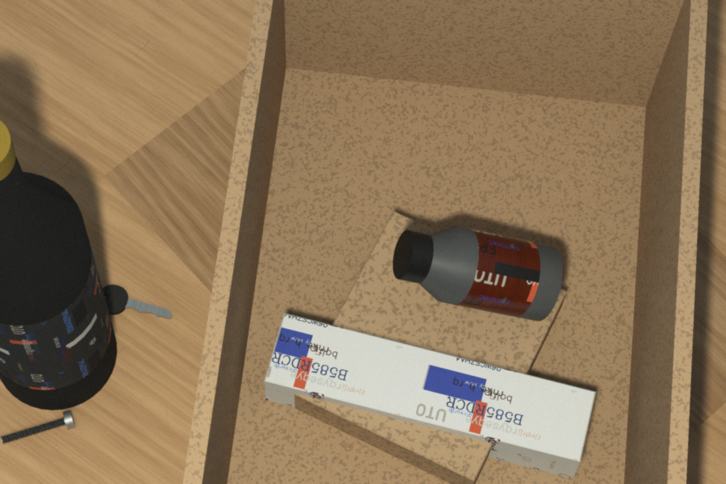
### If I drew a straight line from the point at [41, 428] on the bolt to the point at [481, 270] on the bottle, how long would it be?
roughly 28.7cm

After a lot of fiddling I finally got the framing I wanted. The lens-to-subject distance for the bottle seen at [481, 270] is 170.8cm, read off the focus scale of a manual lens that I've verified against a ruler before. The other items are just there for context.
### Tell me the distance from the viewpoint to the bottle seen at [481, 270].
That's given as 170.8cm.

